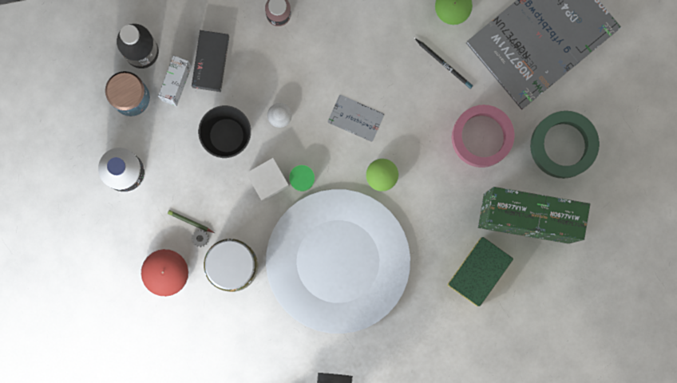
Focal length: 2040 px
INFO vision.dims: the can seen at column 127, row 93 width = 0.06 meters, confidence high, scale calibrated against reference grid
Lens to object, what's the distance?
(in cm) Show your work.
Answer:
Physical span = 6.0 cm, as given
Edge pixels: (113, 107), (141, 80)
Span in pixels = √((141 − 113)² + (107 − 80)²) = 39 px
Depth = focal length × physical span / span in pixels = 2040 × 6.0 / 39 = 313.8 cm
